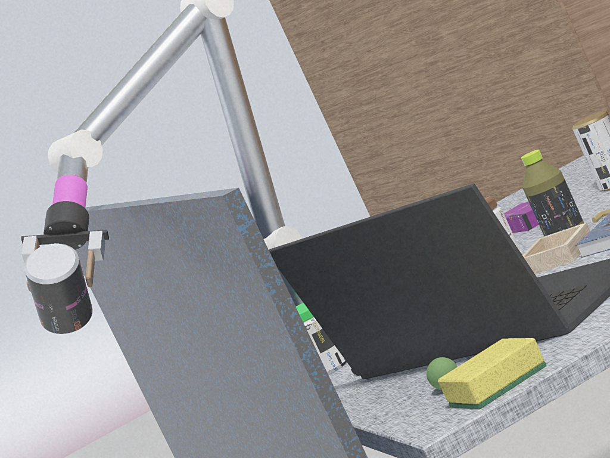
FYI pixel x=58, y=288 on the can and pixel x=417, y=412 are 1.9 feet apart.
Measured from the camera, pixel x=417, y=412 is 6.7 feet away.
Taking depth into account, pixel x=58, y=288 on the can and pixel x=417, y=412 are 1.9 feet apart.
